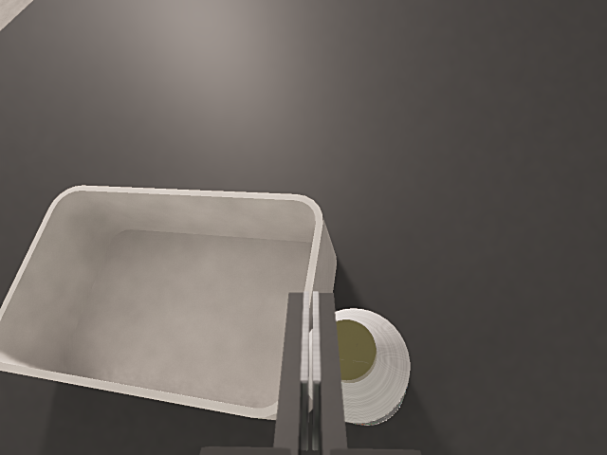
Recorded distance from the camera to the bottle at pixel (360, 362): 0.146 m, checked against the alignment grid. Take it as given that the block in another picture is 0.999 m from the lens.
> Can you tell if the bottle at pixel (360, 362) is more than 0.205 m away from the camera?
No.
